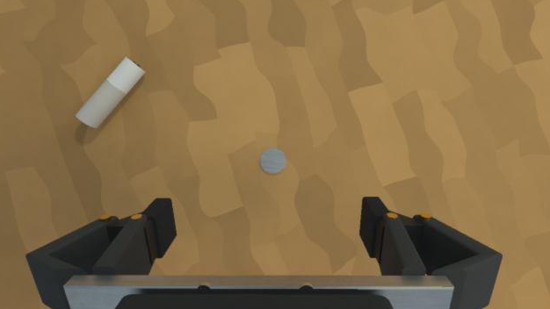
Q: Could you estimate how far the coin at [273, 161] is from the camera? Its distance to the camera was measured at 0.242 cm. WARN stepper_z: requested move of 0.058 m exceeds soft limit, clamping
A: It looks closer to 0.242 m, so I'd double-check that 0.242 cm.
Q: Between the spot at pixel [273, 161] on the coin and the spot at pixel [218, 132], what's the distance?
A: 0.057 m
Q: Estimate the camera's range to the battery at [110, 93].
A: 0.224 m
